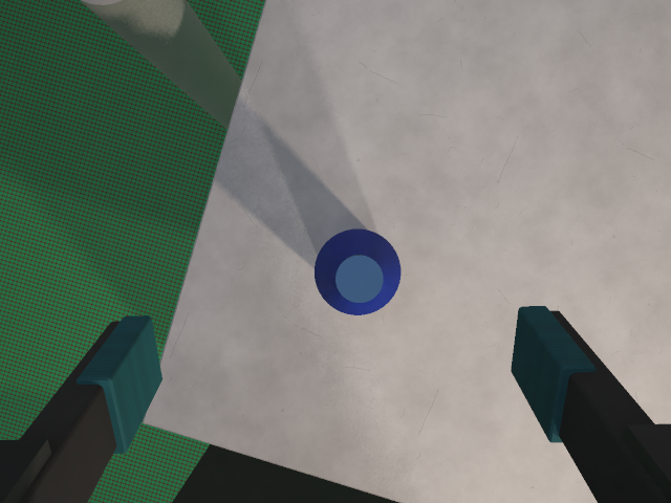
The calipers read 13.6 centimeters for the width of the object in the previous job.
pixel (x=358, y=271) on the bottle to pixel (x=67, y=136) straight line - 127.2 centimeters.
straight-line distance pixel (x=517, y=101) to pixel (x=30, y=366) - 136.9 centimeters.
